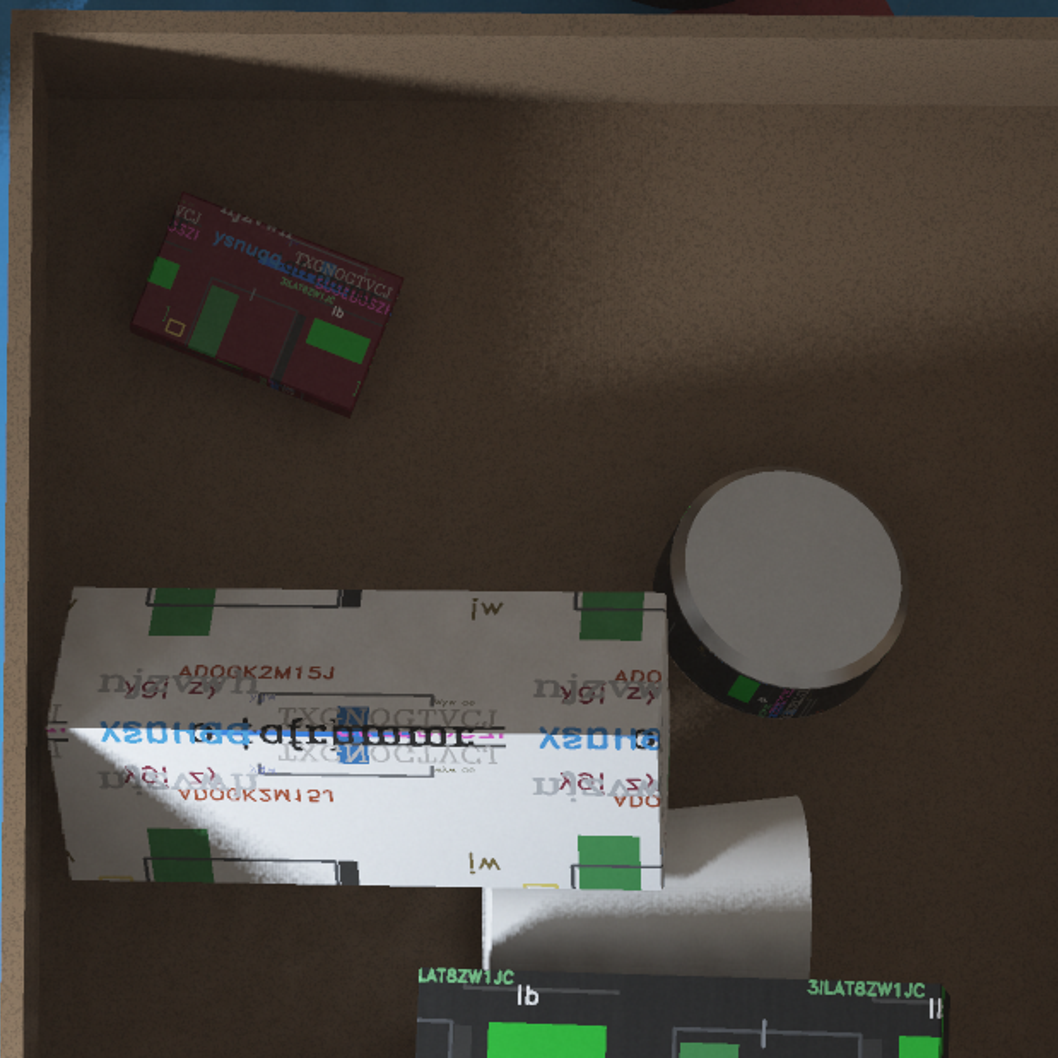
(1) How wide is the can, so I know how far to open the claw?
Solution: 0.08 m
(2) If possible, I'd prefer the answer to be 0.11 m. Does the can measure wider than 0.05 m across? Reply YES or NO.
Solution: YES
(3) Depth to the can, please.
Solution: 1.51 m
